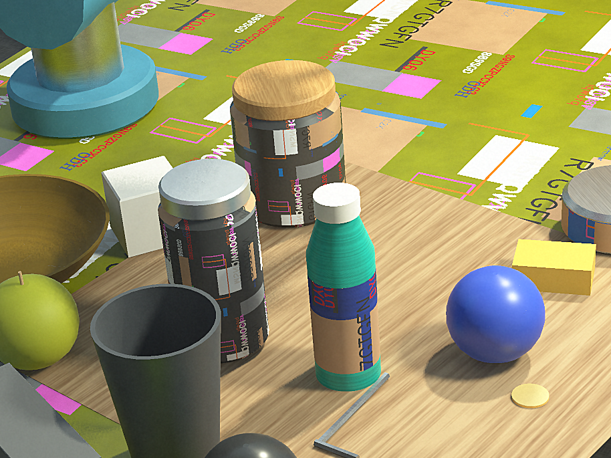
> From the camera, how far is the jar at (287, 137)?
45.3 in
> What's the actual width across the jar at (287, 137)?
3.4 in
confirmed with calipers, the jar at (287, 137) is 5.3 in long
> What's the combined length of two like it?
10.6 in
